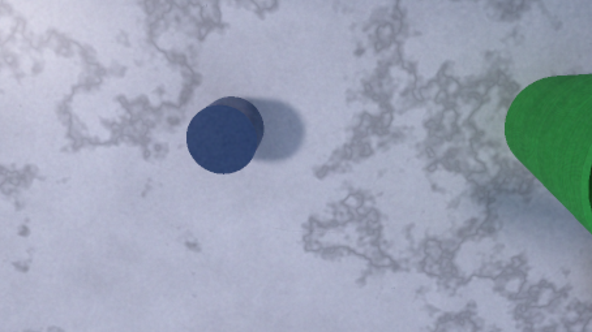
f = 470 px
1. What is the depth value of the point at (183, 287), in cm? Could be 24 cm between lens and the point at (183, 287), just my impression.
Somewhere near 31.4 cm.
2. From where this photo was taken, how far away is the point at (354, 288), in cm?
Depth: 31 cm.
